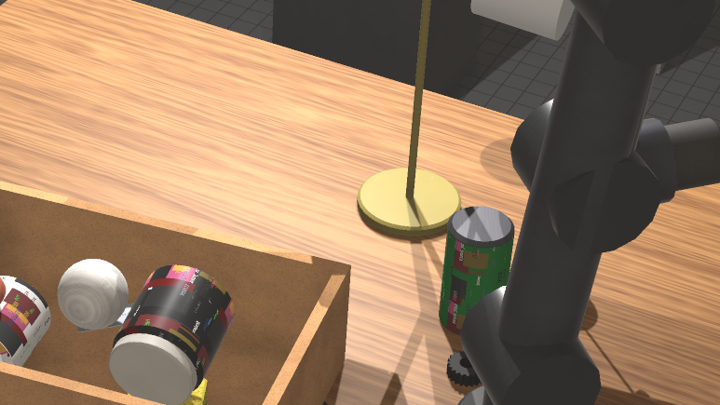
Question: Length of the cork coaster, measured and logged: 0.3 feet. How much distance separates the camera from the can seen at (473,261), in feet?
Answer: around 6.6 feet

